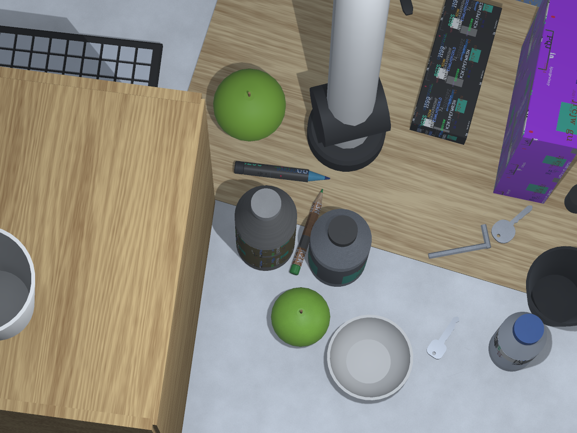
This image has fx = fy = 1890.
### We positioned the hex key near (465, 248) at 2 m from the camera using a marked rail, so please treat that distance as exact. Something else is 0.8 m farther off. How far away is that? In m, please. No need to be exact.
2.8

